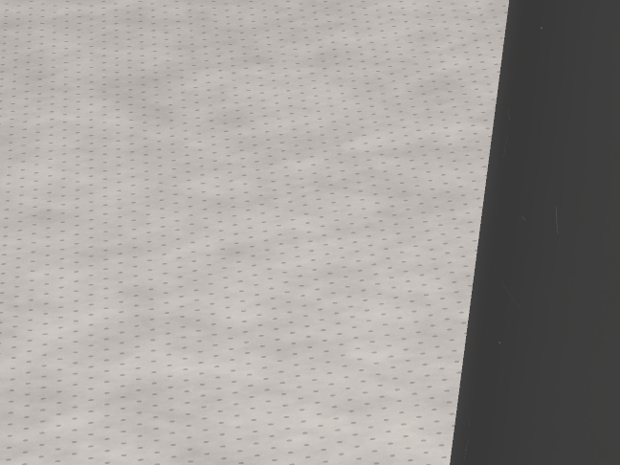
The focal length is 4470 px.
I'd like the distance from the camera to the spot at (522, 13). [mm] Around 638 millimetres
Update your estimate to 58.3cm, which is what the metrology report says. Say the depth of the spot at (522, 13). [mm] 583 millimetres
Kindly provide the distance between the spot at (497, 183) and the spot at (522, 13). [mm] Around 26 millimetres
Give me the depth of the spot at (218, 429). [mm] Around 2858 millimetres
